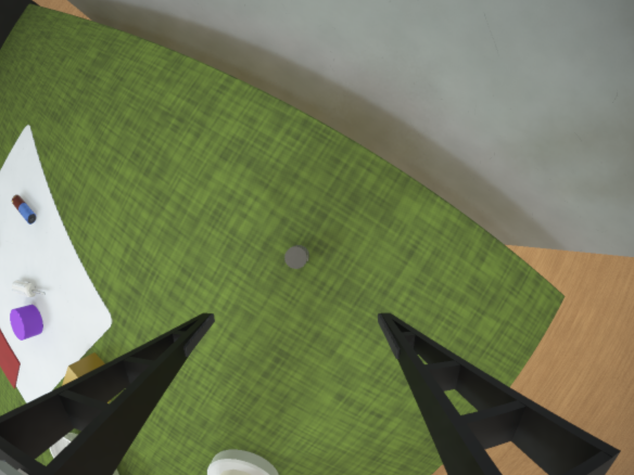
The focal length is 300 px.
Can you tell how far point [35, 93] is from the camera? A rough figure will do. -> About 12 in
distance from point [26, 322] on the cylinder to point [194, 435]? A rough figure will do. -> About 11 in
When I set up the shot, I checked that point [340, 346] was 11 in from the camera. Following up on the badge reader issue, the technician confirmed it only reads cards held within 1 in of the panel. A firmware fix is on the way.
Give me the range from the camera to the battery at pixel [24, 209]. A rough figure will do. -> About 11 in
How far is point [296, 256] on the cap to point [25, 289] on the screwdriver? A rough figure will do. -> About 16 in
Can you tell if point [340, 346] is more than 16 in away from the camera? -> Nope
